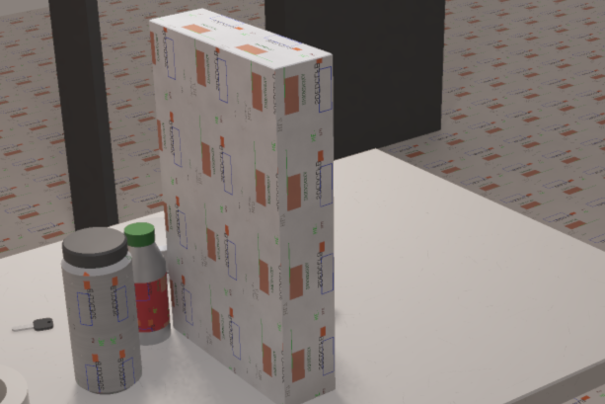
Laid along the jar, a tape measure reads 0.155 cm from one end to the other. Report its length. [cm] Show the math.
0.155 cm can't be right, so I'll go by the picture.
Distance from the camera ≈ 110.9 cm
Opposite edges: (93, 227), (109, 393)
Apparent size = √((109 − 93)² + (393 − 227)²) = 167 px
Focal length ≈ 1210 px
True size = distance from the camera × apparent size ÷ focal length = 110.9 × 167 ÷ 1210 = 15.3 cm
